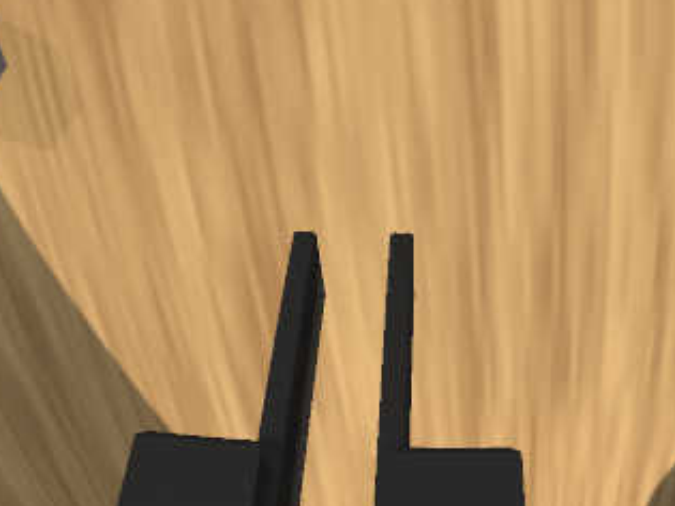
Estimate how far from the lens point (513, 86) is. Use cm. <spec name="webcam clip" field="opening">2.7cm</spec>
16.1 cm
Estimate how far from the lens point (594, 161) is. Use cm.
17 cm
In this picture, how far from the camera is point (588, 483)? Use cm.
22.9 cm
